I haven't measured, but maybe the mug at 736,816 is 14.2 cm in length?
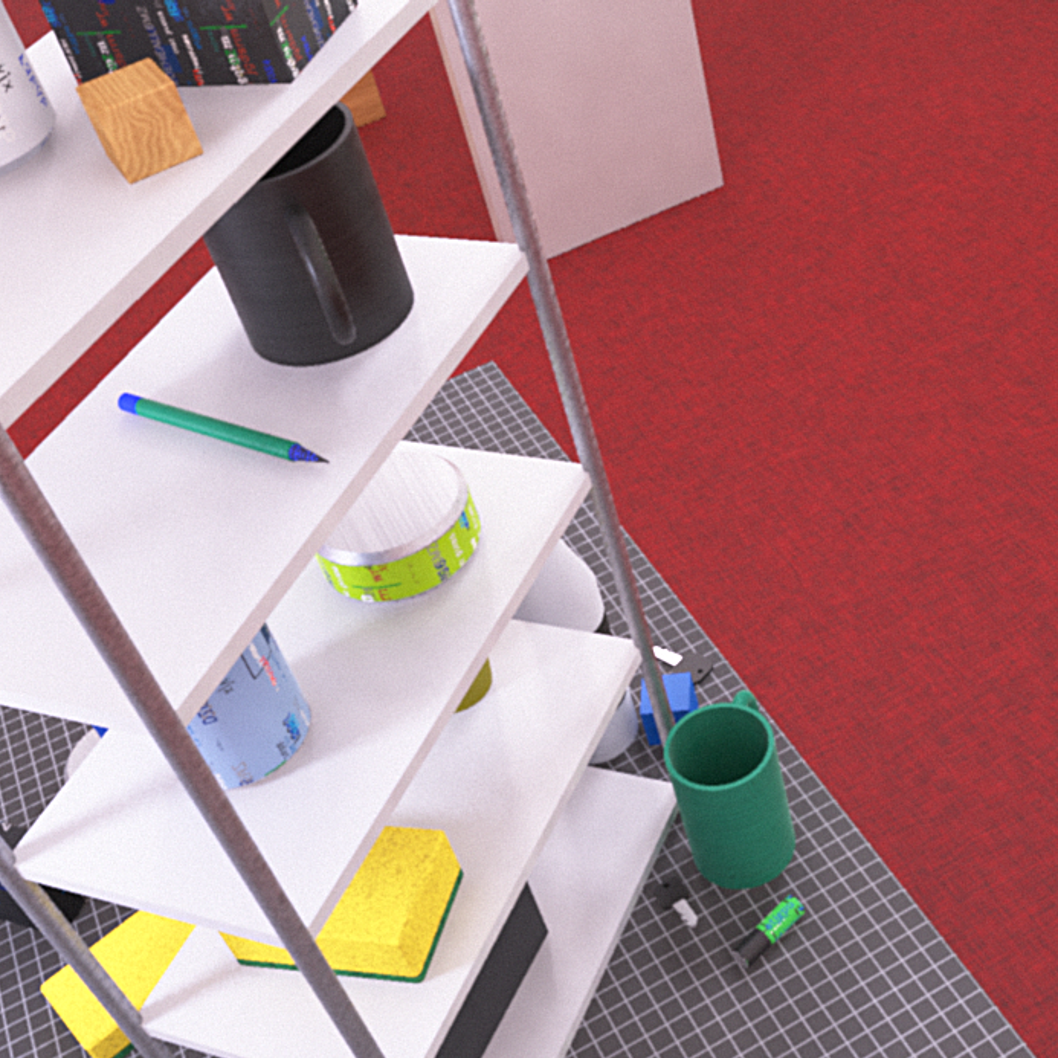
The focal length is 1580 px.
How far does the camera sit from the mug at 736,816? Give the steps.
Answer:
Physical span: about 11.6 cm
Endpoints: (706, 706), (759, 884)
Span in pixels = sqrt((759 - 706)^2 + (884 - 706)^2) = 186 px
Depth = focal length * physical span / span in pixels = 1580 * 11.6 / 186 = 98.5 cm
